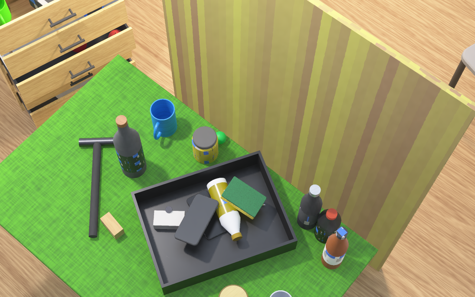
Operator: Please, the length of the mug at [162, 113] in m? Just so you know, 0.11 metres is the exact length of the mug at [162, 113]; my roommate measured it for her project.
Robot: 0.11 metres
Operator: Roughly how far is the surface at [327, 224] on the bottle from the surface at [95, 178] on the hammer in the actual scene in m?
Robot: 0.64 metres
